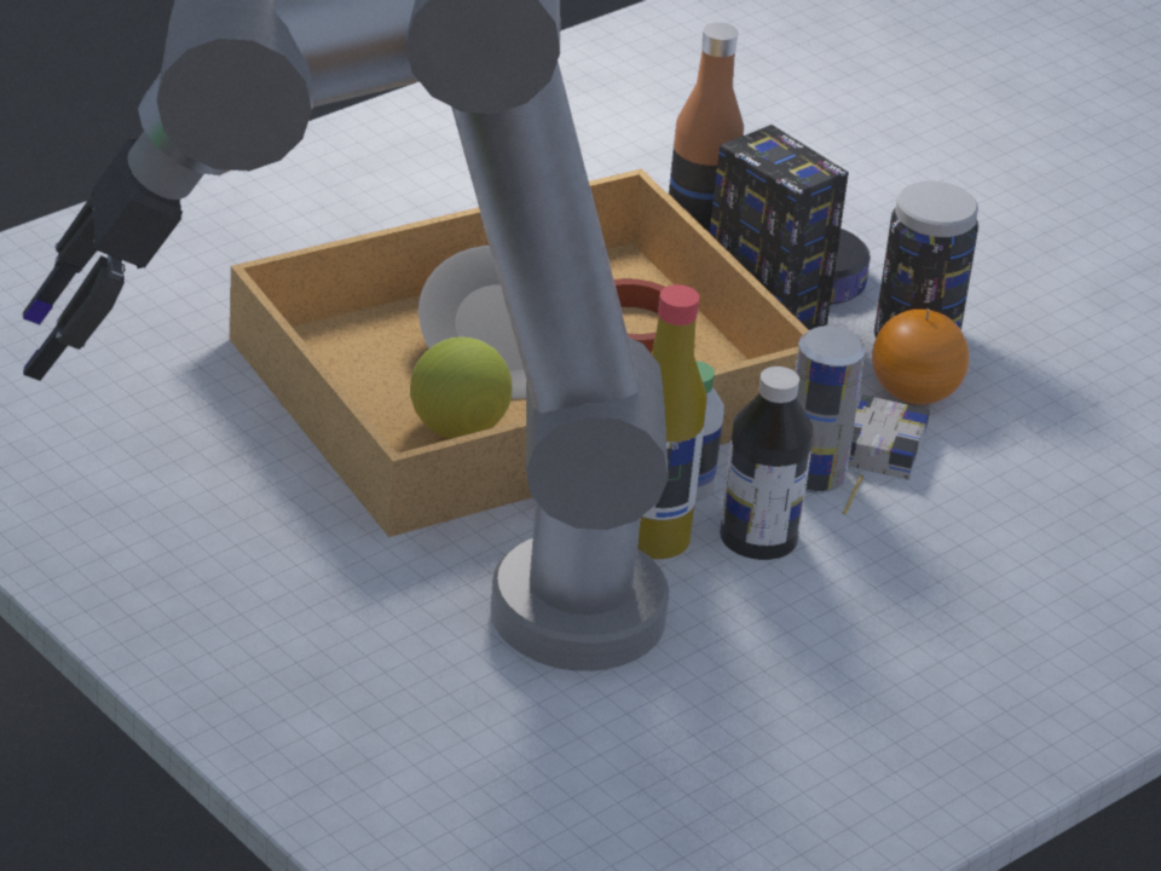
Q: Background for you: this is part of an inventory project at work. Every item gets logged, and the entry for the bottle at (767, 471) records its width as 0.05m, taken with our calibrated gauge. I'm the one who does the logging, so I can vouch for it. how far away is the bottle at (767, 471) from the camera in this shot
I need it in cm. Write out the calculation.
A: True span ~ 5.0 cm (given)
Endpoints: (729, 458), (807, 468)
Span in the image = sqrt((807 - 729)**2 + (468 - 458)**2) = 79 px
Focal length ~ 3520 px
Depth = focal length * true span / span in the image = 3520 * 5.0 / 79 = 222.8 cm
